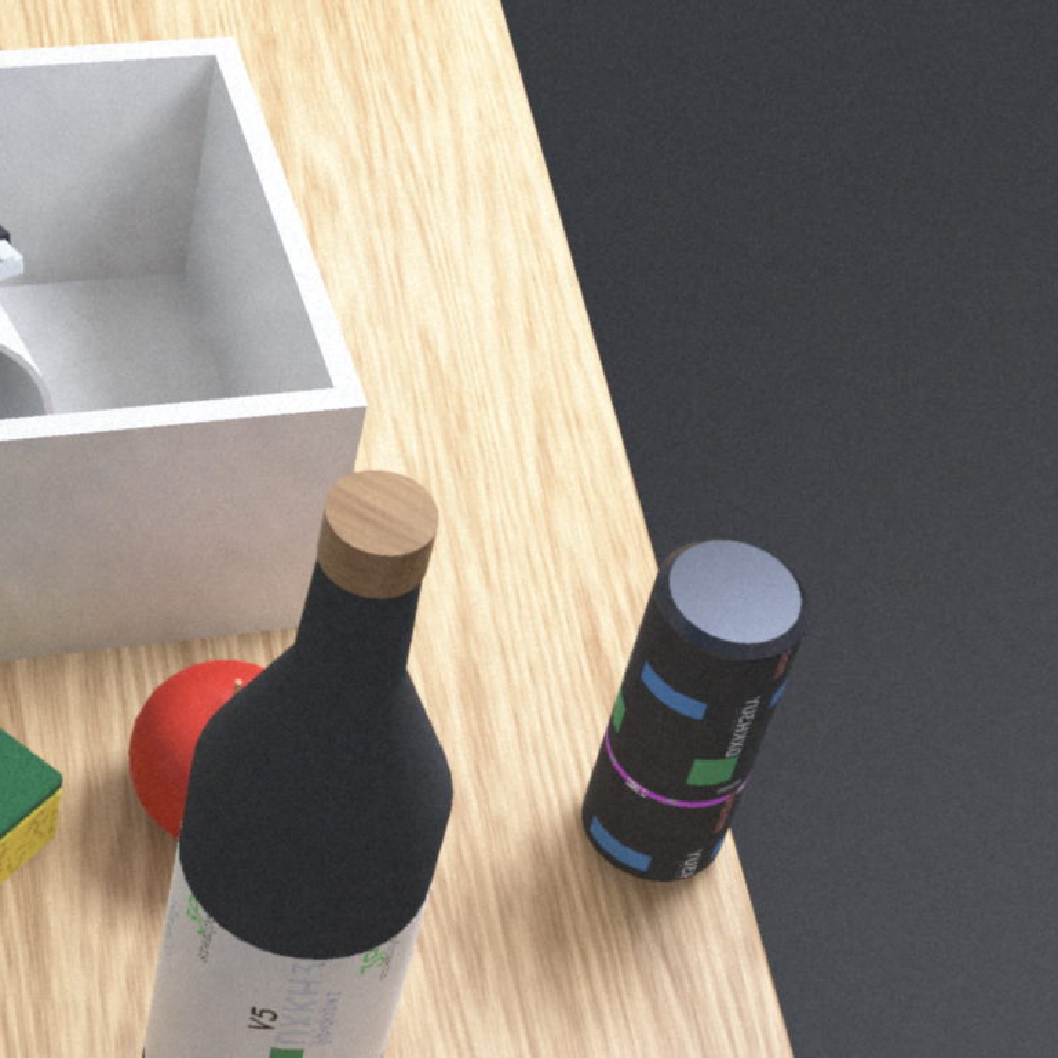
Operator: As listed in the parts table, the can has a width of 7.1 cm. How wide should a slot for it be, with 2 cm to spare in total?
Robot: 9.1 cm
